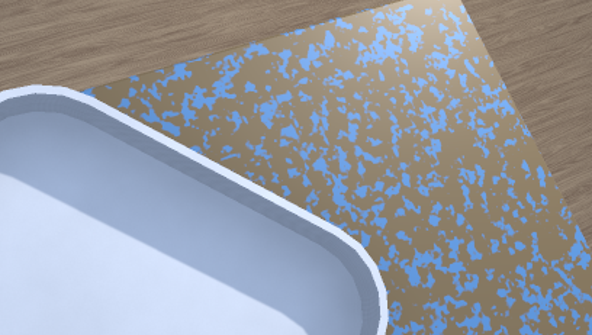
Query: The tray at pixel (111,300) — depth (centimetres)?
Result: 42.6 centimeters
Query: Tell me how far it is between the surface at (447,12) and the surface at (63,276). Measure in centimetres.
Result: 31.3 centimeters
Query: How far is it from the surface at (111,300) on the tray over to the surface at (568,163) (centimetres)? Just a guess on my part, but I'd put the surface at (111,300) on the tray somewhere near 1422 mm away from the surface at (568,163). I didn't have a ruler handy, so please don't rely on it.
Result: 133.7 centimeters
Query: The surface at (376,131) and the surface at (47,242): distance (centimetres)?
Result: 21 centimeters
